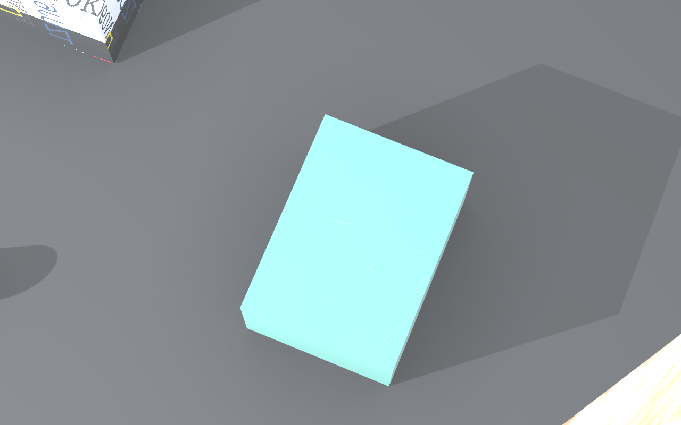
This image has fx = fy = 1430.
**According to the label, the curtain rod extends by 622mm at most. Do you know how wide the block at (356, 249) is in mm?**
49

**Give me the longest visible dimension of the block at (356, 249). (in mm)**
70

